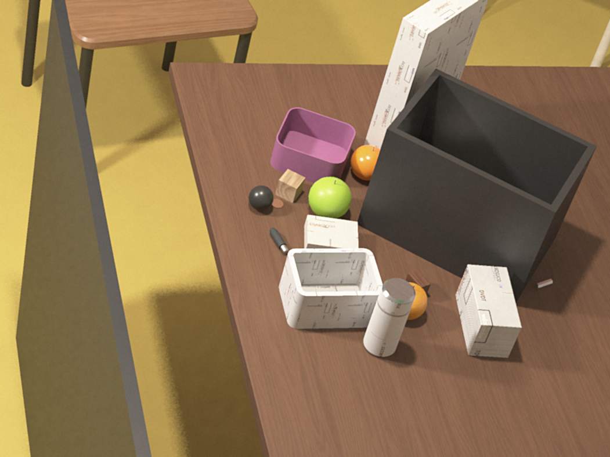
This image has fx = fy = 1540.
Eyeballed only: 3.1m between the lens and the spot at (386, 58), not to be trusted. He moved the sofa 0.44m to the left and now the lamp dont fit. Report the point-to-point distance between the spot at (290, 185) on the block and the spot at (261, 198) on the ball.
0.07m
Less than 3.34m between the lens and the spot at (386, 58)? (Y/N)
N
